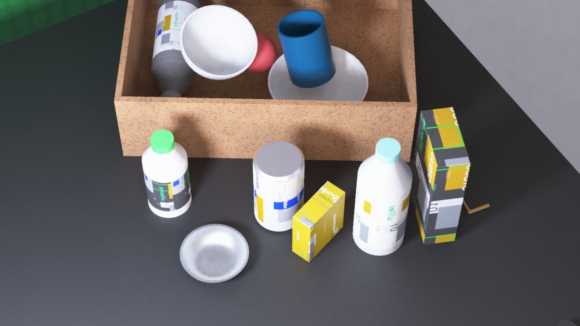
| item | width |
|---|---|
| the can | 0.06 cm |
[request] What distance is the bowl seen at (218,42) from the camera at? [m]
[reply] 1.74 meters.
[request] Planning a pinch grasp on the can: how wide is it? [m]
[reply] I think there's been a mix-up: it looks like 0.06 meters, not 0.06 cm.
